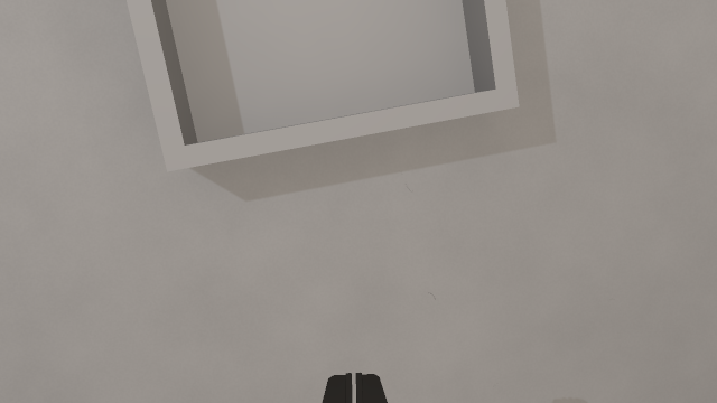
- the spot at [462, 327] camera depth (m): 0.203
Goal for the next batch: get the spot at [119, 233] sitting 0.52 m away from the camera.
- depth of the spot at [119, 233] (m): 0.186
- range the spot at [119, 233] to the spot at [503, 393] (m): 0.152
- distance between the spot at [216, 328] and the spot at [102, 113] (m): 0.083
